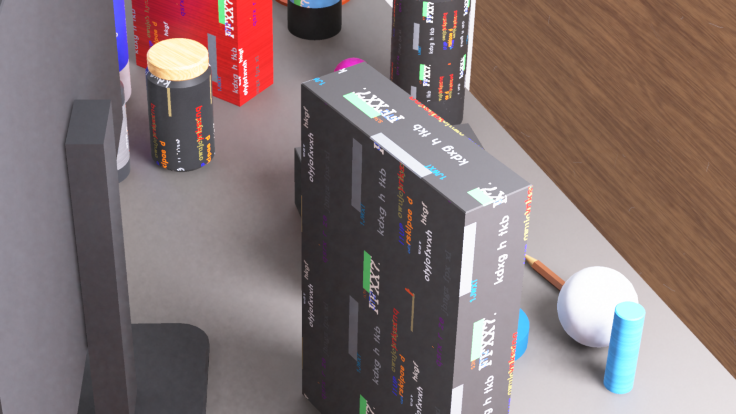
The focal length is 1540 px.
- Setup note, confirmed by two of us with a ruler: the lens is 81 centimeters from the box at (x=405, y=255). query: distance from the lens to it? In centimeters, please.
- 81 centimeters
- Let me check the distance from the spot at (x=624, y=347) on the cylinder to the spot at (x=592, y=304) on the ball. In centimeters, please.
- approx. 4 centimeters
